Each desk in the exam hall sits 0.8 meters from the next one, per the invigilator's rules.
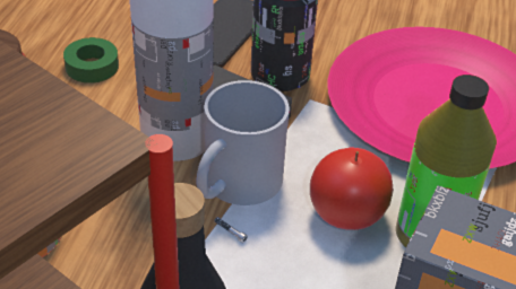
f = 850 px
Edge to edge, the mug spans 0.08 meters.
